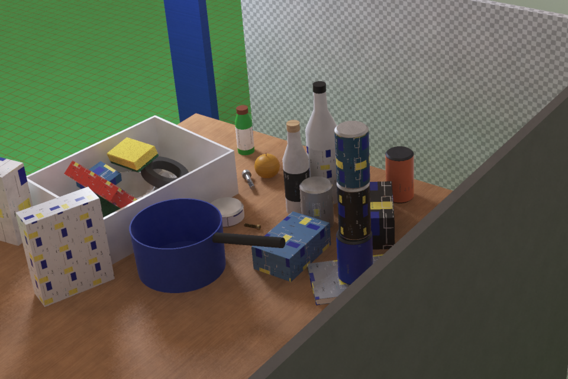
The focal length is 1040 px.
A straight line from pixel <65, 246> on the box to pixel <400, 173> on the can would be 0.78 metres long.
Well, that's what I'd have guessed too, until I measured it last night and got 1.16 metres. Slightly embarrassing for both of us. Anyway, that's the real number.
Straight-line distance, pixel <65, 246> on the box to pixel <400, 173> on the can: 1.16 metres.
